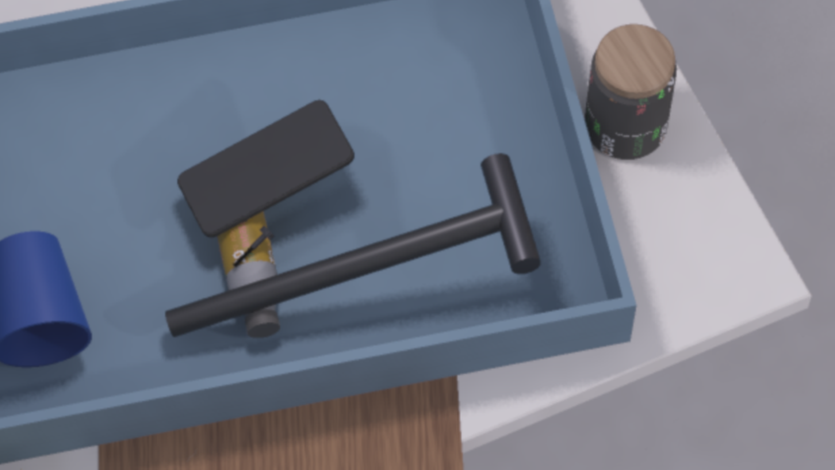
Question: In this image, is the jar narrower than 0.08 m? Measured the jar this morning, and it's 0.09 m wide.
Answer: No

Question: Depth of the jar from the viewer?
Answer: 3.53 m

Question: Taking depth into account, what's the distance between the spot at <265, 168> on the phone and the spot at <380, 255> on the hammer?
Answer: 0.17 m

